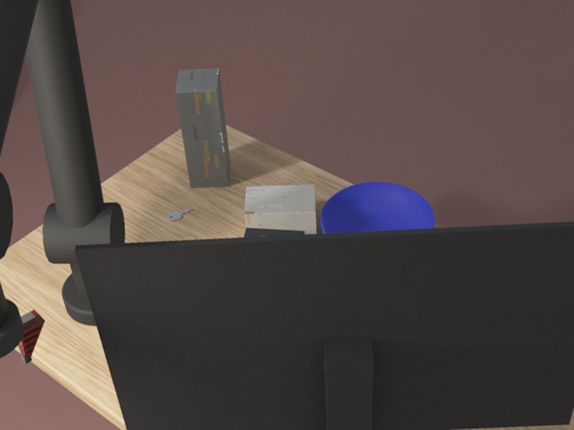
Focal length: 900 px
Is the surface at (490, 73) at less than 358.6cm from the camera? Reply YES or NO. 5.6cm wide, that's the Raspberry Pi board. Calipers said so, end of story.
YES

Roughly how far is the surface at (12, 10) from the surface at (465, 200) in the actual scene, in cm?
178.6cm

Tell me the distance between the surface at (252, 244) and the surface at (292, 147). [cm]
190.9cm

